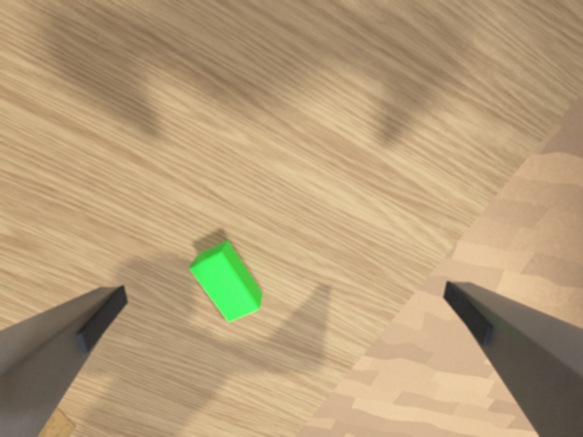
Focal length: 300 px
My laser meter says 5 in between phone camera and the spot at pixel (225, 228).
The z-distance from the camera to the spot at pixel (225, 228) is 5 in.
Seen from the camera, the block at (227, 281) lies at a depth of 5 in.
